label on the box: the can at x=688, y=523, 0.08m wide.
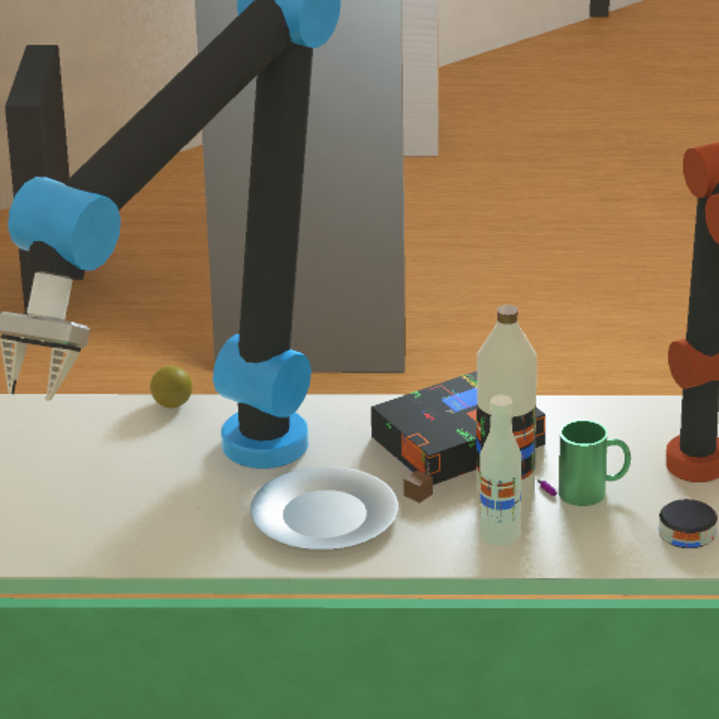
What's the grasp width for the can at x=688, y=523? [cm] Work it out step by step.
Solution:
Physical span = 8.0 cm (as stated)
Answer: 8.0 cm
